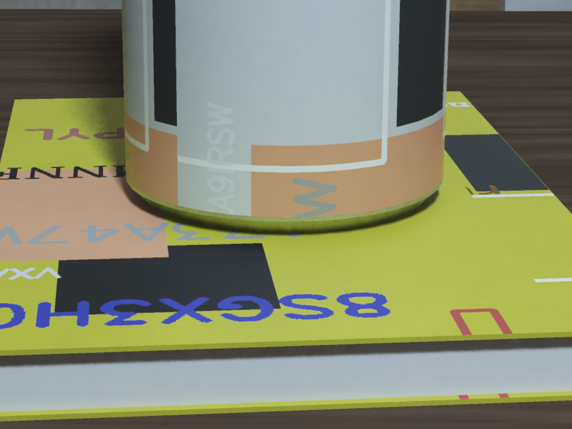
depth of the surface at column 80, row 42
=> approximately 61.6cm
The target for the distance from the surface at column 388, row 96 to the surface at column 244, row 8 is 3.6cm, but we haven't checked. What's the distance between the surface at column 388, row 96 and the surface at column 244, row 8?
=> approximately 3.7cm
